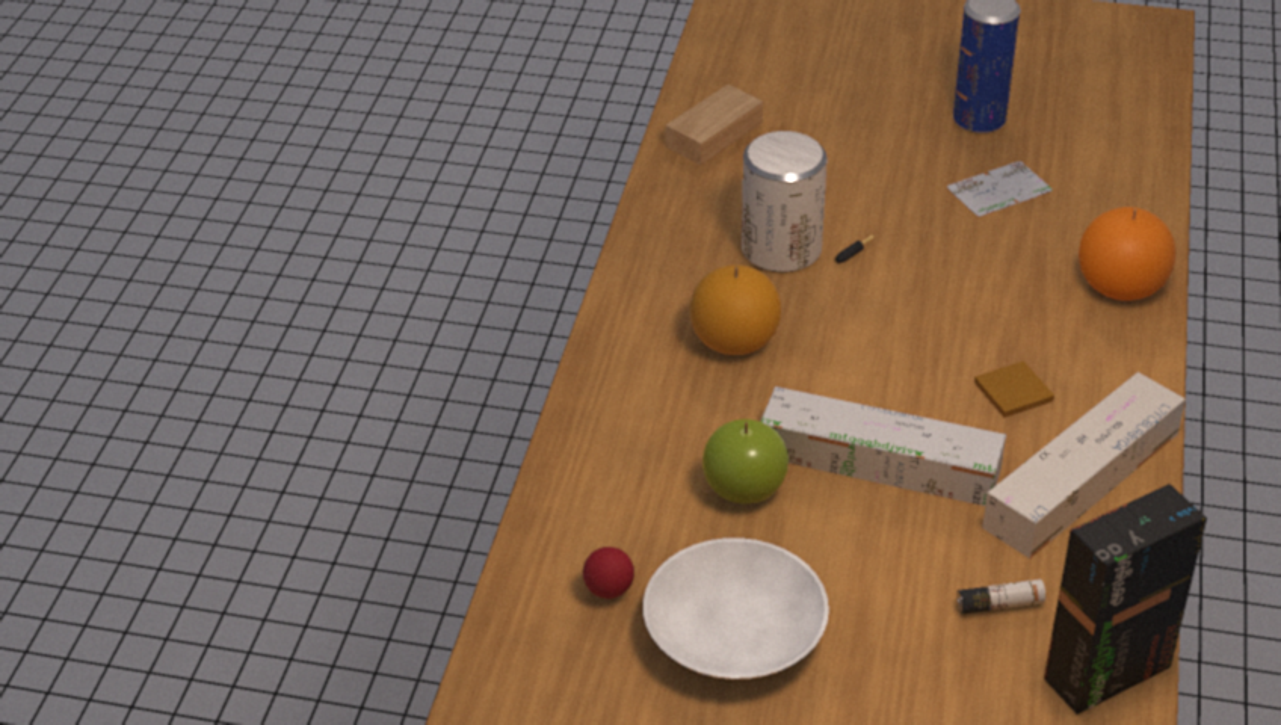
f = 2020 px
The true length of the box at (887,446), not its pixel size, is 0.19 m.
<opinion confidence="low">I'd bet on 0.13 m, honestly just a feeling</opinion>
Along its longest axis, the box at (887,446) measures 0.19 m.
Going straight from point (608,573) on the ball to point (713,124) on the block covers 0.6 m.
